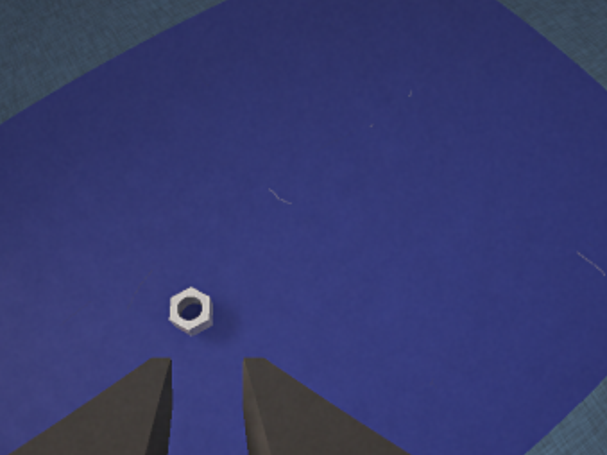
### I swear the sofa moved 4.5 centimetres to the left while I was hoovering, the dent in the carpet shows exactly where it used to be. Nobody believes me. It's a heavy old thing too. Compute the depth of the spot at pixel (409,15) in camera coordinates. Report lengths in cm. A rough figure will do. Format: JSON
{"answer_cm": 37}

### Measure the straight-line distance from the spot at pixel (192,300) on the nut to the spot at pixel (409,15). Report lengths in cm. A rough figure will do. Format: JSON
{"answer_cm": 25}

